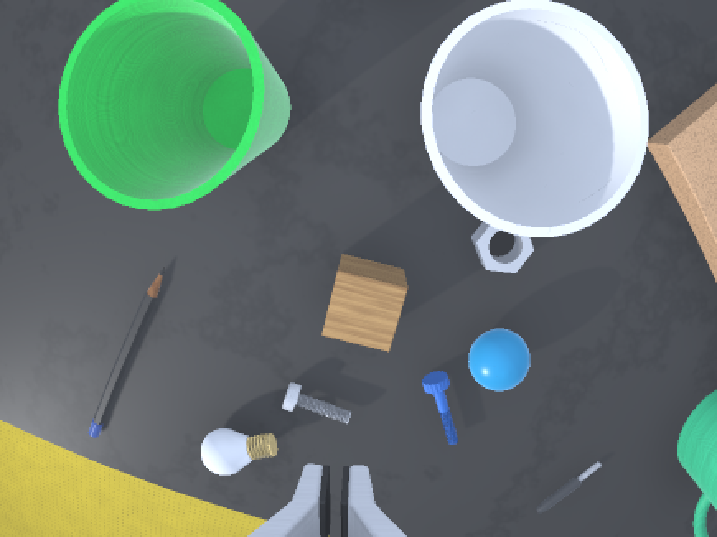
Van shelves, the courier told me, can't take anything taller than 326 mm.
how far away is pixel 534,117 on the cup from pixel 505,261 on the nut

~72 mm

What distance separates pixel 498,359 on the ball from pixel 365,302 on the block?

~71 mm

